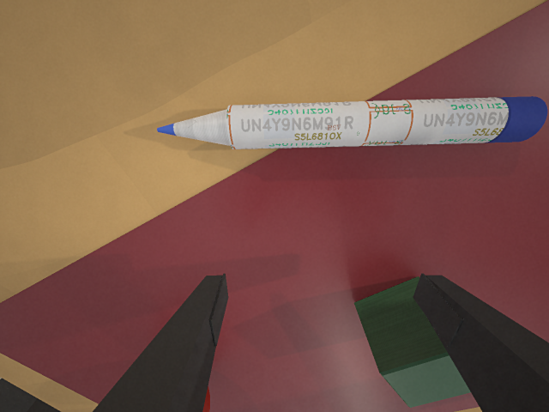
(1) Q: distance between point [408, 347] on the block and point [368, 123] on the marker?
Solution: 11.1 cm
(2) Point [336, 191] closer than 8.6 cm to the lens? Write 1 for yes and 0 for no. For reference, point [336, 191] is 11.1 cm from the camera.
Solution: 0
